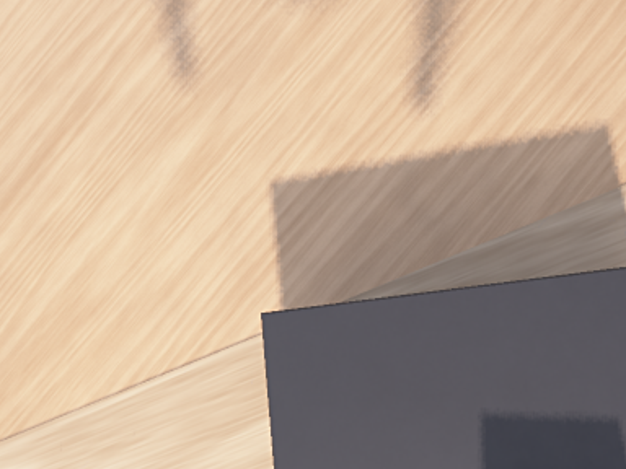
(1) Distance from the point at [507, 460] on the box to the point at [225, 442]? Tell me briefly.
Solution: My estimate is 12.2 cm.
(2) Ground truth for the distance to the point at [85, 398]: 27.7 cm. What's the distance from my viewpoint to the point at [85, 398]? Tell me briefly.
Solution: It's 27.7 cm.
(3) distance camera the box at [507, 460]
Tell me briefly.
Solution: 18.1 cm from the camera.
